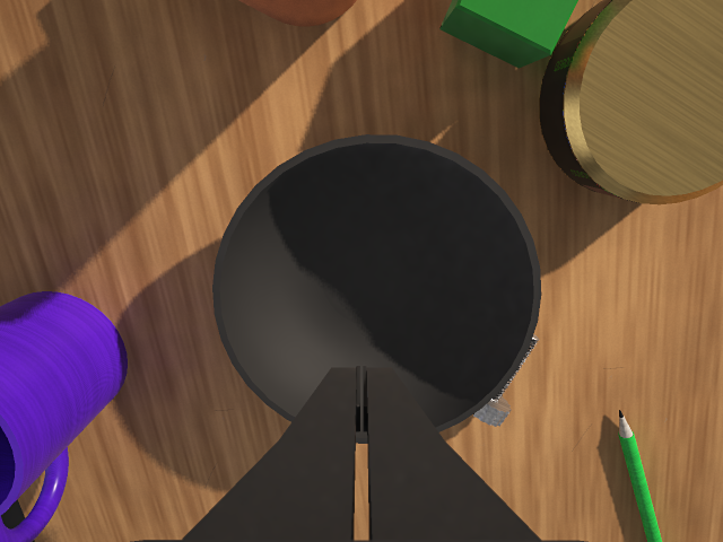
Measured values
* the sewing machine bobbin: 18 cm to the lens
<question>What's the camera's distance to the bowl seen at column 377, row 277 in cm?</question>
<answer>approximately 22.5 cm</answer>
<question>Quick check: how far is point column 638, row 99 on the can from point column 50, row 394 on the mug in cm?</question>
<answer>approximately 25.4 cm</answer>
